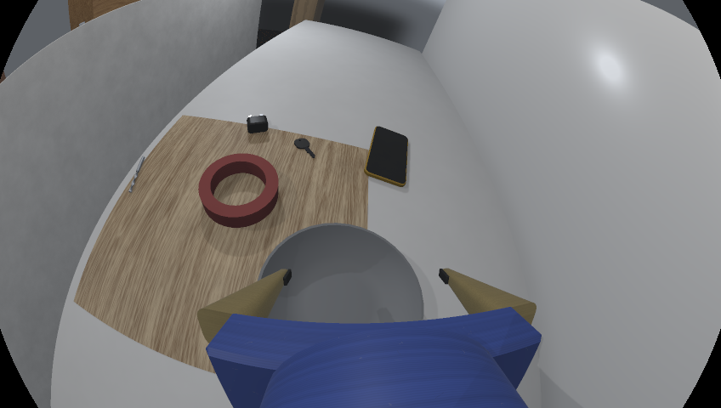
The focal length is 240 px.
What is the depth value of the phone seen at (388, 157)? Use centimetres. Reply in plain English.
That's 41.6cm.
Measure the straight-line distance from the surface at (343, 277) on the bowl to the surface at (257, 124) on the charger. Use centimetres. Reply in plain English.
Just about 28.4cm.
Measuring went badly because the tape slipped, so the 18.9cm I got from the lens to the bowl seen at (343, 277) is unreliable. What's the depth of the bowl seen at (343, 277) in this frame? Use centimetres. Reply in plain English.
Maybe 26.6cm.
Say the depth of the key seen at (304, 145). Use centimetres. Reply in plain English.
Its depth is about 38.2cm.
